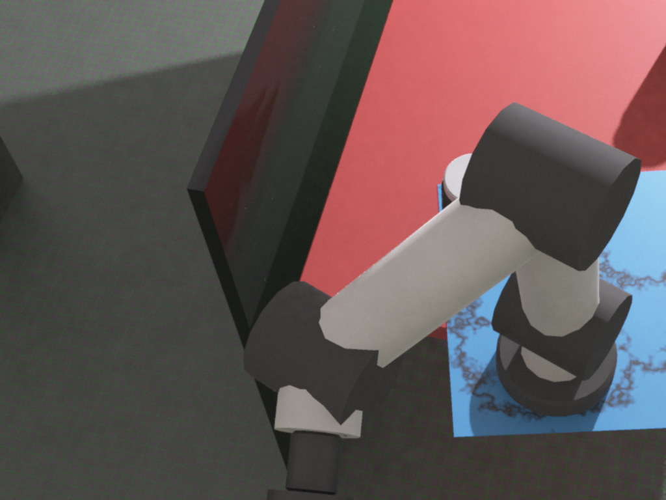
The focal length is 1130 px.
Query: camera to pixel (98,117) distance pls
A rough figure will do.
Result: 258 cm.
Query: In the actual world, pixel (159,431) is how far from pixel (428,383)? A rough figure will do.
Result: 52 cm.
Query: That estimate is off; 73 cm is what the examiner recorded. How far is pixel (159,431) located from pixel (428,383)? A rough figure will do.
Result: 73 cm.
